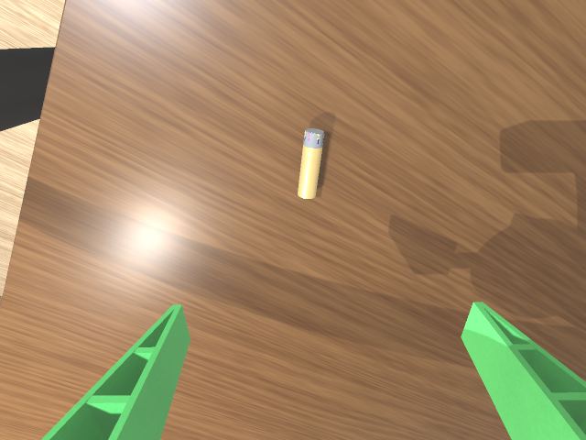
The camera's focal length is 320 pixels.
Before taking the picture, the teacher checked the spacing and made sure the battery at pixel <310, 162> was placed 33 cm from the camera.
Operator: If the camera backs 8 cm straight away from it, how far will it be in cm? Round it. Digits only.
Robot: 41
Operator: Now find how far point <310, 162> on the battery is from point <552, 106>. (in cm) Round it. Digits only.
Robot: 25
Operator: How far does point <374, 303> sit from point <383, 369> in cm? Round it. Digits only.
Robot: 15
